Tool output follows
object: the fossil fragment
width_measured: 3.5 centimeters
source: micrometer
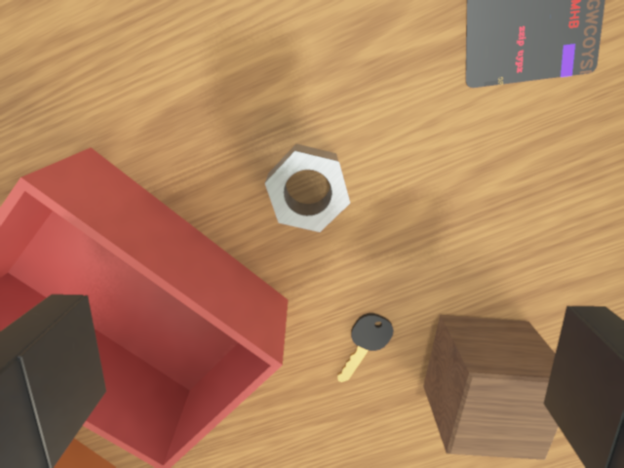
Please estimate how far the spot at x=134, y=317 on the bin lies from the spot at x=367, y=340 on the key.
12.1 centimeters.
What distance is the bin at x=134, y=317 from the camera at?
22.4 centimeters.
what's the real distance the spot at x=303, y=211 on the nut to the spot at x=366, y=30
7.8 centimeters.
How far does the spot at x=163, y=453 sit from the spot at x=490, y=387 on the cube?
15.1 centimeters.
